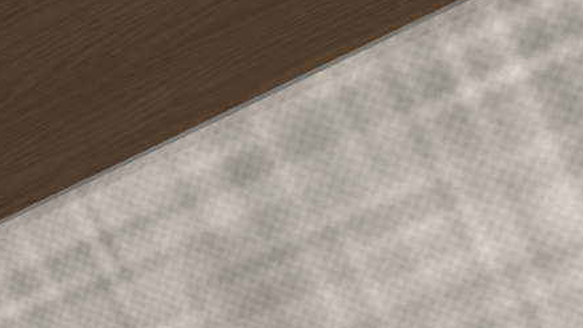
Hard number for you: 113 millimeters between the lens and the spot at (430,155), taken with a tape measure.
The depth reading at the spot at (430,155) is 113 millimeters.
